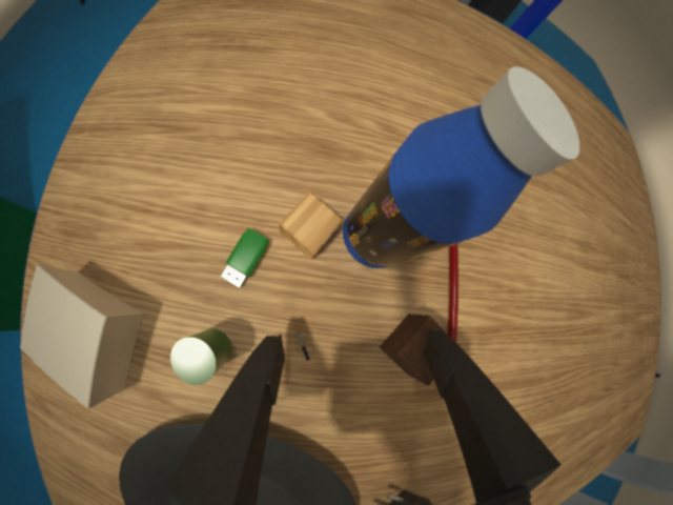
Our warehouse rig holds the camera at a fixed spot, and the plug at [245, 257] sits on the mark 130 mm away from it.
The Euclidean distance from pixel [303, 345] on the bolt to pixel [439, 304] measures 81 mm.
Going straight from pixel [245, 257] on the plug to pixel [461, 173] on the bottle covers 105 mm.
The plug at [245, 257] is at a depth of 130 mm.
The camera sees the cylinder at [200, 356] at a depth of 93 mm.
